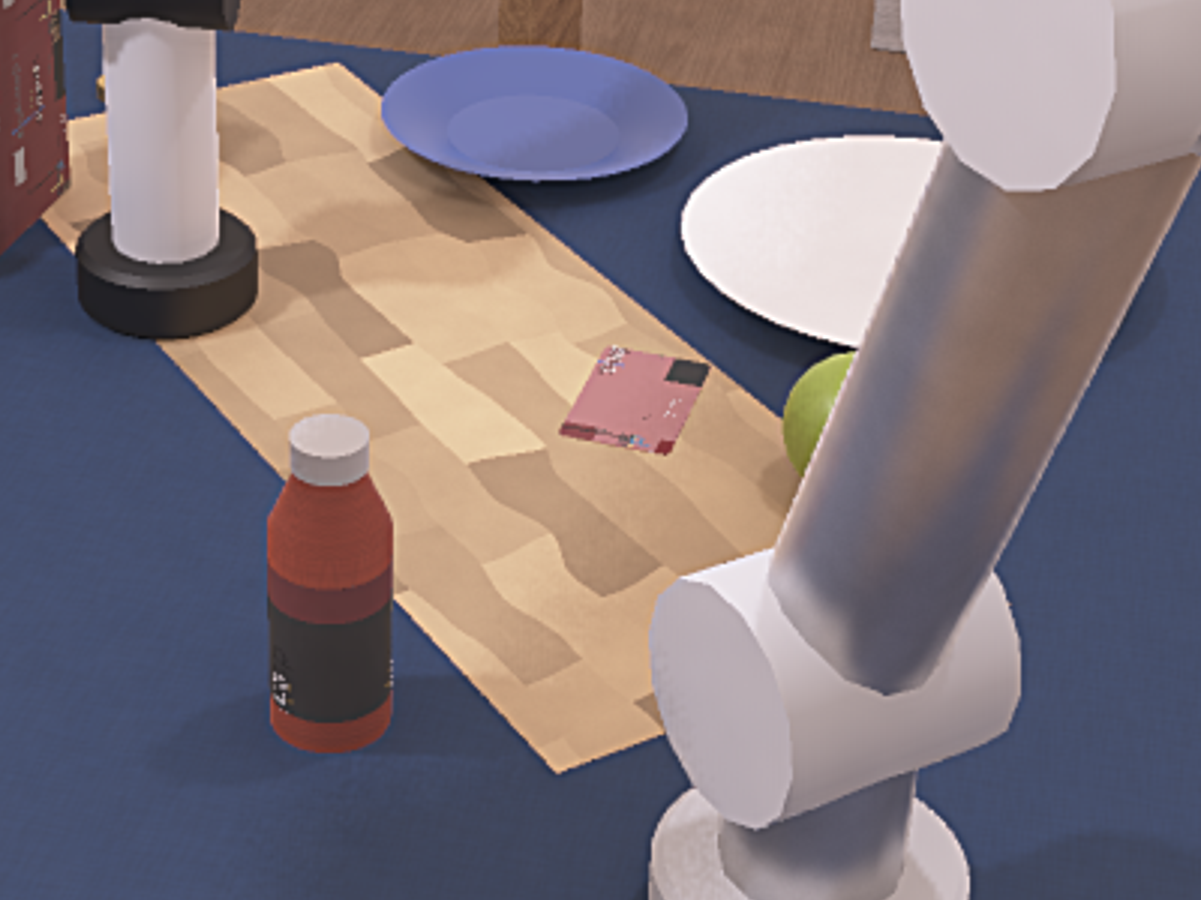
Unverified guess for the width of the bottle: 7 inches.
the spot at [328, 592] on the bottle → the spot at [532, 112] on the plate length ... 22.9 inches
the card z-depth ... 51.2 inches
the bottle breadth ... 1.8 inches
